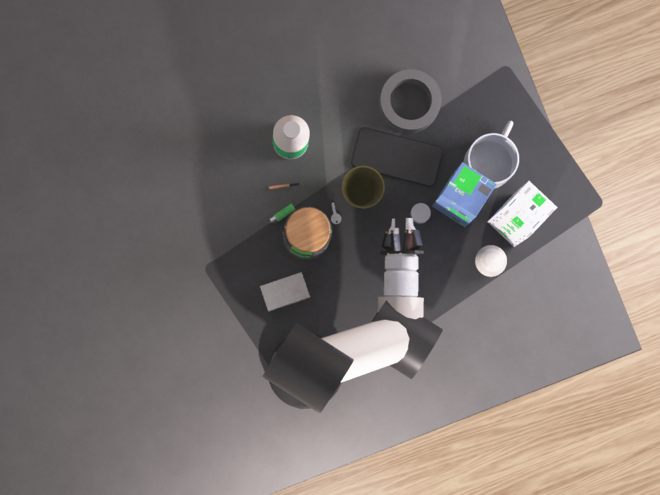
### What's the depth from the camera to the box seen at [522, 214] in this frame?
About 11.1 ft.

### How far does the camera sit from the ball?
It's roughly 11.6 ft from the lens.

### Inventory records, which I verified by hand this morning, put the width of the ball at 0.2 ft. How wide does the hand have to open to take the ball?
It's 0.2 ft, as stated.

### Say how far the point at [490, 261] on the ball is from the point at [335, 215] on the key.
1.1 ft

